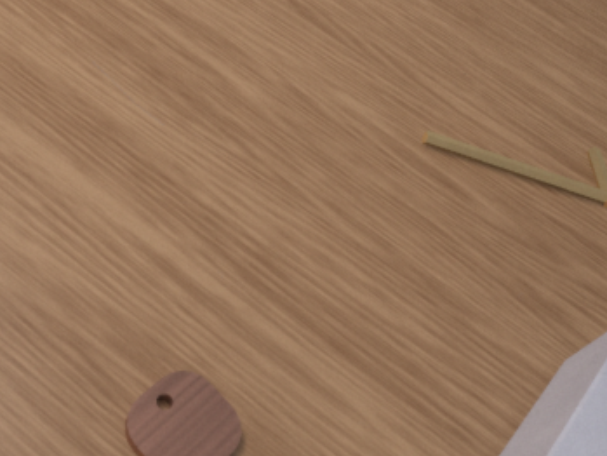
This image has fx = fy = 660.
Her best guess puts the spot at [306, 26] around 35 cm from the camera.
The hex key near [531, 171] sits 26.8 cm from the camera.
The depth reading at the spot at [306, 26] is 28.2 cm.
